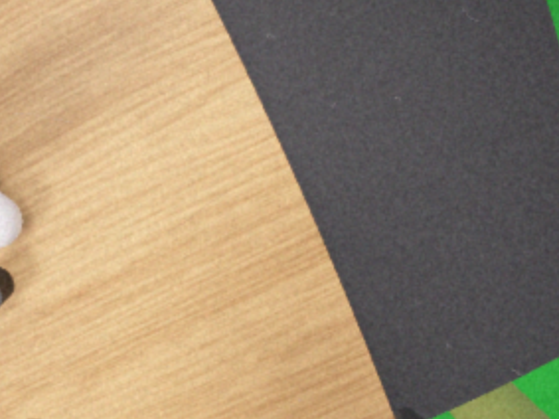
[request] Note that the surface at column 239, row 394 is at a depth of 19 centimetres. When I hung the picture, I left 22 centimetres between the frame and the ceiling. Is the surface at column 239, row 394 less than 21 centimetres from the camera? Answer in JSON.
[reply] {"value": true}
